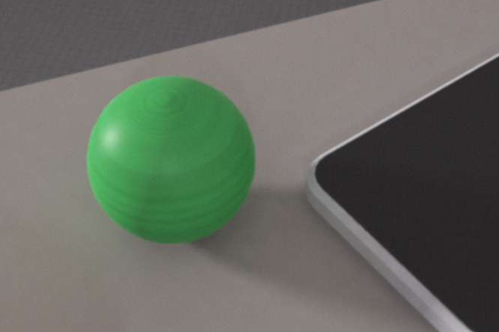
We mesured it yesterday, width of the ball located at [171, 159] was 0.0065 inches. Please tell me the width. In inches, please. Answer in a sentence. That 0.0065 inches doesn't fit this picture. I'd estimate 1.5 inches.
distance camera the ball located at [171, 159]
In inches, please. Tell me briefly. About 7 inches.
